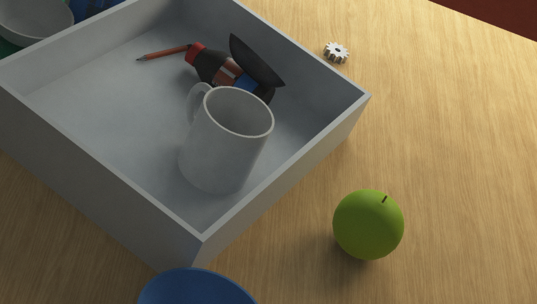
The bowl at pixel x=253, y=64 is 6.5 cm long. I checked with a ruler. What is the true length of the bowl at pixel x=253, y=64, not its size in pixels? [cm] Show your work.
Actual size: about 6.5 cm (as stated)
No estimate is needed, so the answer is 6.5 cm.
